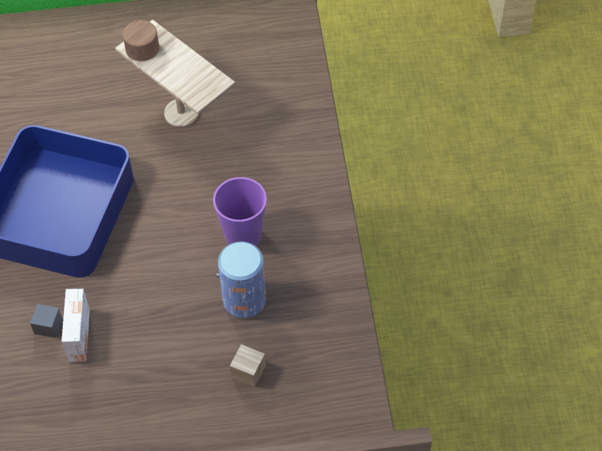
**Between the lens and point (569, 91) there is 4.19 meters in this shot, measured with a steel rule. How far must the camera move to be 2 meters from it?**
2.19 meters

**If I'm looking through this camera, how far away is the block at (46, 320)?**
2.55 meters

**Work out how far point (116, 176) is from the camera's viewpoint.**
2.78 meters

